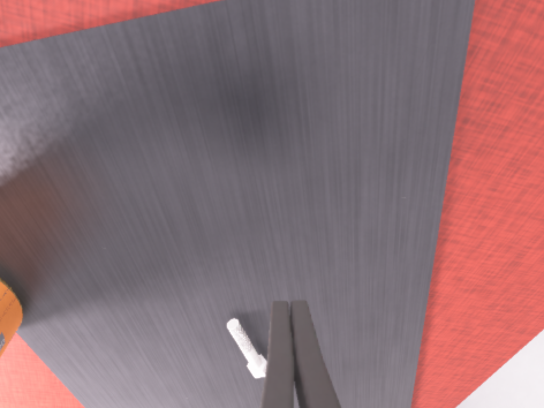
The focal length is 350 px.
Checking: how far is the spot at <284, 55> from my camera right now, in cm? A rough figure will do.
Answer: 14 centimetres
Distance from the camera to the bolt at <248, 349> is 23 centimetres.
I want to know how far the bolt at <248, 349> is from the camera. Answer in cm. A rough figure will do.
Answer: 23 centimetres
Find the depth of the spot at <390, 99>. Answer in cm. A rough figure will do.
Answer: 16 centimetres
